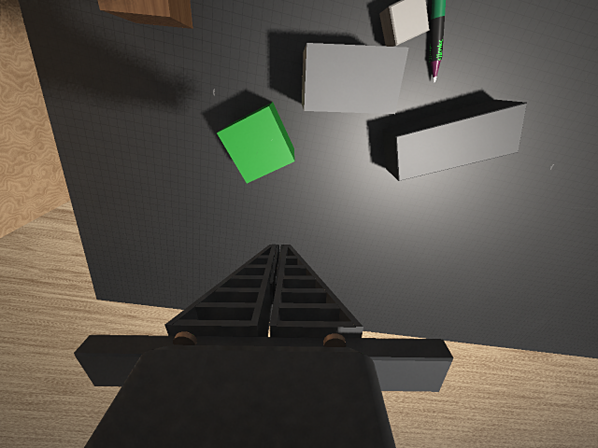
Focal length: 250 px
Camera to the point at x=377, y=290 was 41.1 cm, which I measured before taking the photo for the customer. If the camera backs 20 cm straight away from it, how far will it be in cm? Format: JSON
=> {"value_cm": 61.1}
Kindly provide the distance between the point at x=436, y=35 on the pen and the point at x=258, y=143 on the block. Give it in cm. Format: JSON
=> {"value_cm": 19.5}
